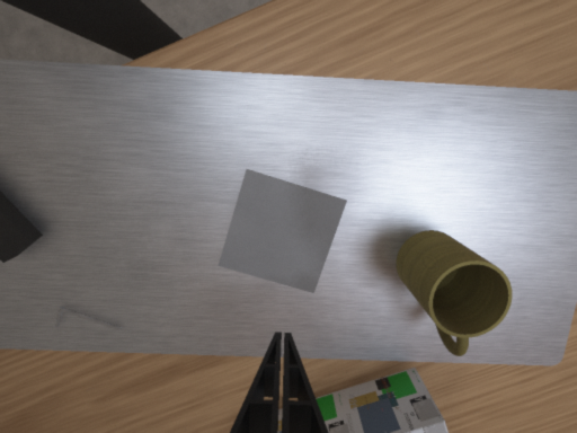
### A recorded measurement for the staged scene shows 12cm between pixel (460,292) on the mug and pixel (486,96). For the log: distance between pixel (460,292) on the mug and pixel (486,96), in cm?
12

